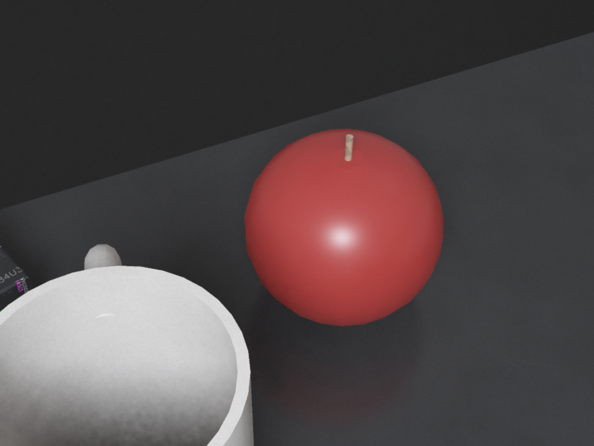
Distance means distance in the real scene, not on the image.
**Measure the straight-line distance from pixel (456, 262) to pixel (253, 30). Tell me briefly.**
About 145 cm, straight-line.

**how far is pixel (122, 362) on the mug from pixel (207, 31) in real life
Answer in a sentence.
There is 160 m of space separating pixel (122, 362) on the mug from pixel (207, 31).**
It looks closer to 155.9 cm, so I'd double-check that 160 m.

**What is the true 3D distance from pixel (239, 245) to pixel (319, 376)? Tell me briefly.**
Just about 7.4 cm.

